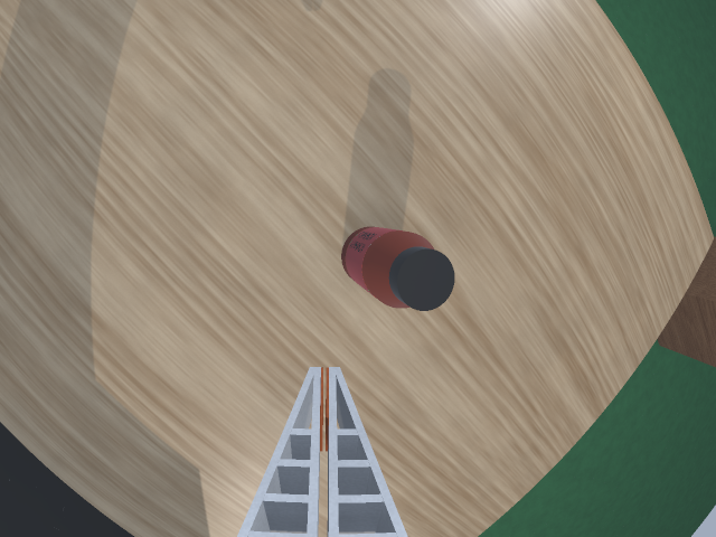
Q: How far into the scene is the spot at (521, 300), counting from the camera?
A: 13 in
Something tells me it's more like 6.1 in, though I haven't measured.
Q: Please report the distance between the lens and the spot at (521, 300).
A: 13 in
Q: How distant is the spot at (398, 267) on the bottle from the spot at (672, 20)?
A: 100.2 in
